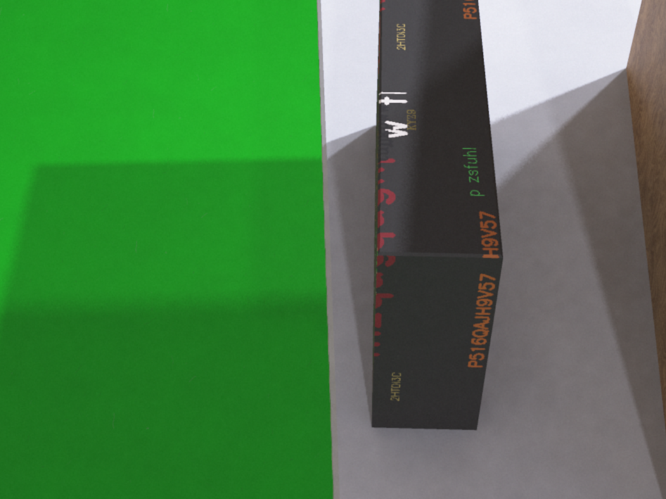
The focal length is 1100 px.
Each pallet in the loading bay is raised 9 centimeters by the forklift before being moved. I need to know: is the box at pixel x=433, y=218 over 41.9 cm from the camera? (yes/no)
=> no
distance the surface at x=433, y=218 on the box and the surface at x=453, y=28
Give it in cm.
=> ~10.1 cm
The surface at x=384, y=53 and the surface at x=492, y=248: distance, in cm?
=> ~10.2 cm
